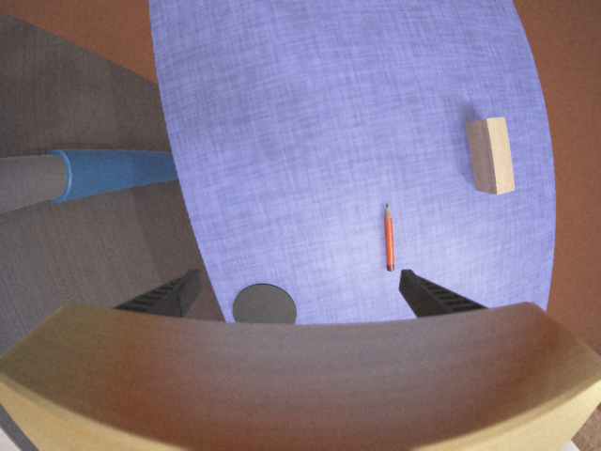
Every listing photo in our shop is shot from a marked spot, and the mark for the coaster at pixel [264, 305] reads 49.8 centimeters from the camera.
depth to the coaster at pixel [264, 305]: 49.8 centimeters.
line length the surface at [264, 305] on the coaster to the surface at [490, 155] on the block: 49 centimeters.
